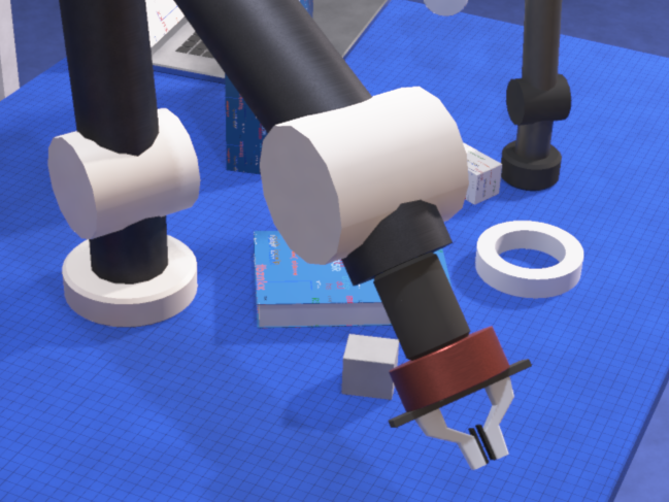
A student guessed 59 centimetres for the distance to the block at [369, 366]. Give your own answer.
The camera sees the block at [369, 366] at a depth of 133 centimetres.
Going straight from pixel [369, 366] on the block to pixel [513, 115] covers 45 centimetres.
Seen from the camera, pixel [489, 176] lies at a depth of 164 centimetres.
